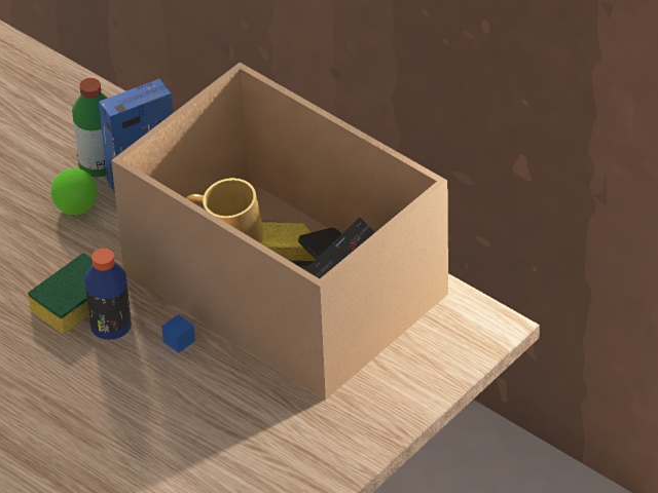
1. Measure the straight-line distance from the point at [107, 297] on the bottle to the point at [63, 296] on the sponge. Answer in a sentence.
That's roughly 0.1 m.
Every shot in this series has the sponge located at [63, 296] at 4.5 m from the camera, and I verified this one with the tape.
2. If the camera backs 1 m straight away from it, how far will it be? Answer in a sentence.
That would be 5.5 m.
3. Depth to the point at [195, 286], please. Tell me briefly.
Depth: 4.46 m.
